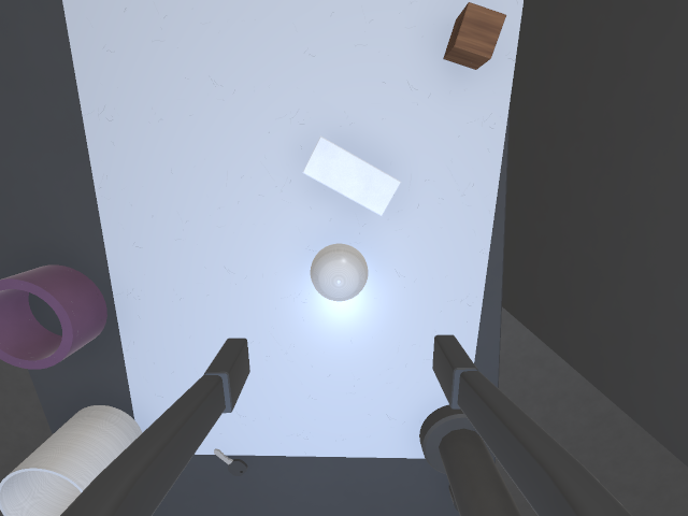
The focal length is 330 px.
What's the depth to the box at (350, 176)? Roughly 272 millimeters from the viewpoint.
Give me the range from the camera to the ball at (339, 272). 294 millimeters.
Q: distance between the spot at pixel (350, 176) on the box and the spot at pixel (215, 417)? Around 201 millimeters, point to point.
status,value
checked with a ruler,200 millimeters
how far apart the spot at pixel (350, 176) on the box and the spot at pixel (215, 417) It comes to 200 millimeters.
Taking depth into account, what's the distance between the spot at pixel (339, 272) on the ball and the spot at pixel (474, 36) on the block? Straight line: 223 millimeters.
